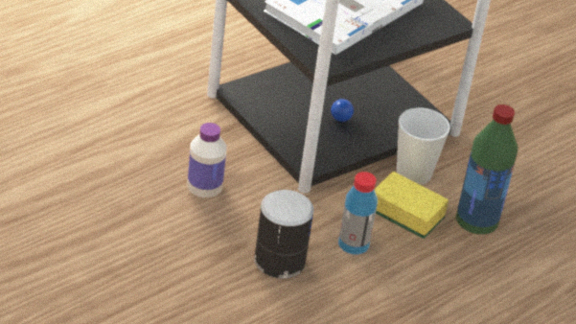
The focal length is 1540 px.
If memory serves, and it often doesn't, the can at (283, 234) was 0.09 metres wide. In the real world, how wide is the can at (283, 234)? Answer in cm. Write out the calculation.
Distance: about 214.3 cm
Endpoints: (258, 231), (308, 237)
Apparent size = sqrt((308 - 258)^2 + (237 - 231)^2) = 50 px
Actual size = distance * apparent size / focal length = 214.3 * 50 / 1540 = 7.0 cm
